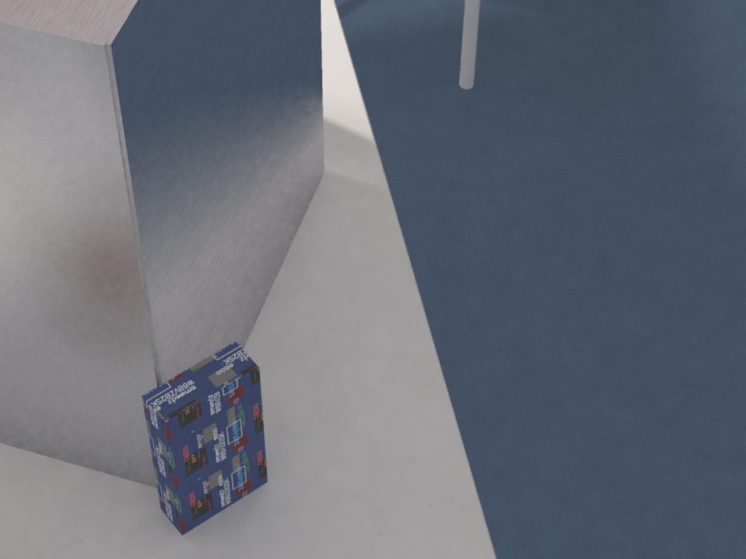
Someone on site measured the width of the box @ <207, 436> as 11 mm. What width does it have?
11 mm can't be right. It looks like about 11 cm.
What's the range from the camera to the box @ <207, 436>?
roughly 145 cm
